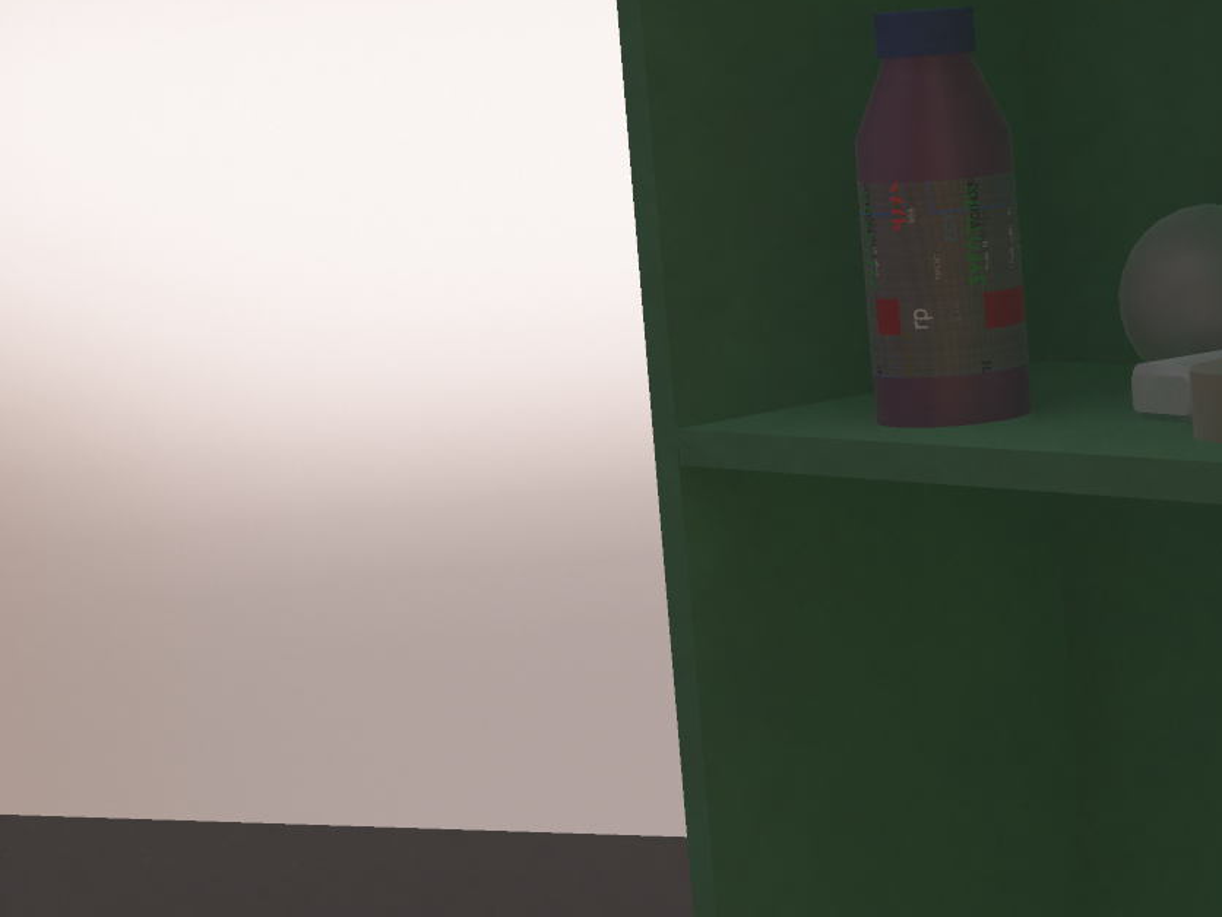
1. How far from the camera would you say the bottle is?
123cm.
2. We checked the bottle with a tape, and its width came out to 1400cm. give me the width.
That 1400cm doesn't fit this picture. I'd estimate 5cm.
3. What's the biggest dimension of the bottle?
12cm.
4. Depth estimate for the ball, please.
124cm.
